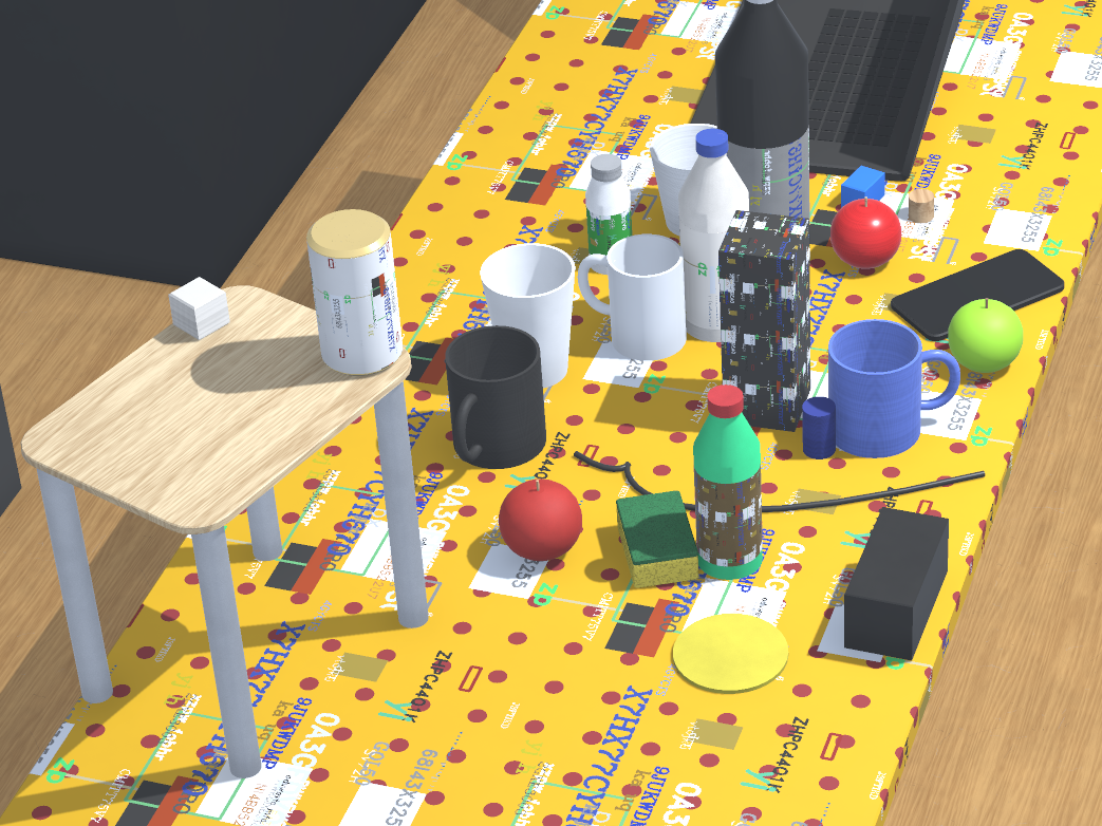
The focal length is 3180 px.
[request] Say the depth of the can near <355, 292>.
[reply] 2.5 m
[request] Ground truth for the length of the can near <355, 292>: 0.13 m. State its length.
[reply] 0.13 m
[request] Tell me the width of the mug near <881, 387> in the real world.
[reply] 0.12 m
